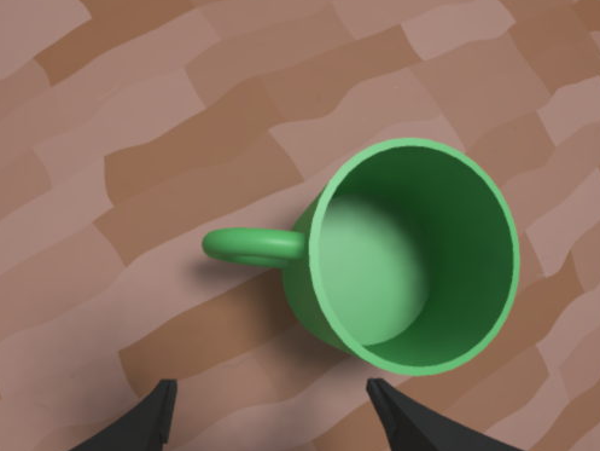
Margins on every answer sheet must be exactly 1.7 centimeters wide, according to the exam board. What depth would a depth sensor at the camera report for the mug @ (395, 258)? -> Roughly 22 centimeters
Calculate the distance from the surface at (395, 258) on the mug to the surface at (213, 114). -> Roughly 12 centimeters
